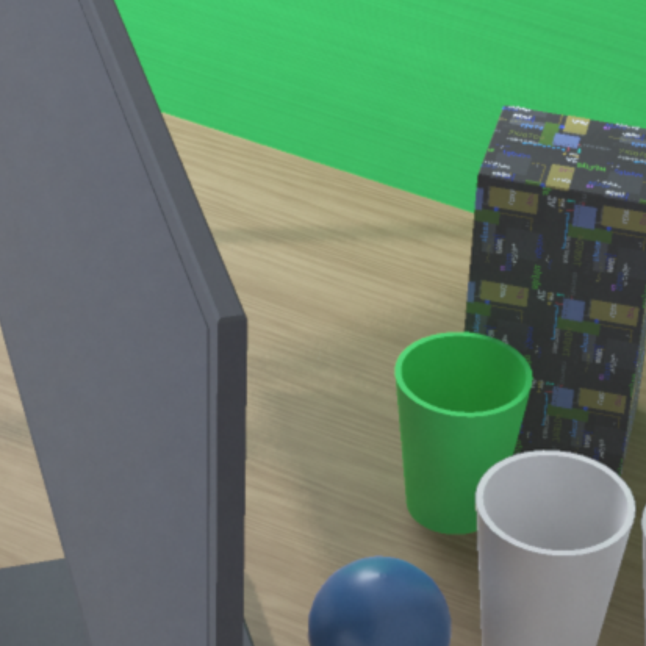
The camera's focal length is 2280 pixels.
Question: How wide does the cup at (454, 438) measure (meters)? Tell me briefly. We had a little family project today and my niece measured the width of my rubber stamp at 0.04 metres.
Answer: Edge to edge, the cup at (454, 438) spans 0.058 m.

